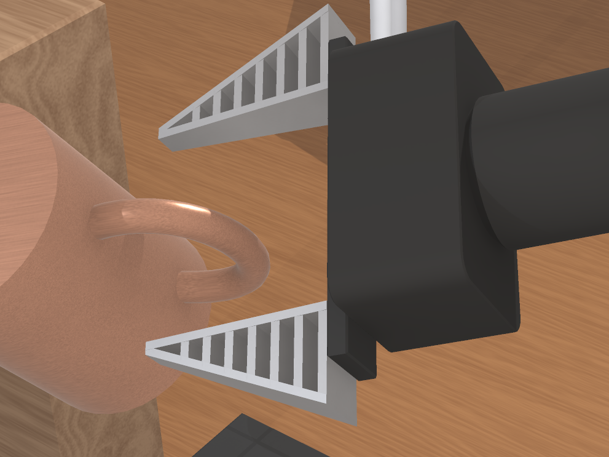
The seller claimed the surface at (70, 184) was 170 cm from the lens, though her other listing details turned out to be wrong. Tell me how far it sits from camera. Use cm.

42.5 cm.

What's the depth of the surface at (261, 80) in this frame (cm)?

45 cm.

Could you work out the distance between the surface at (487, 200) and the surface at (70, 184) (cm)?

11.7 cm.

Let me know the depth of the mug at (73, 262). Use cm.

42.7 cm.

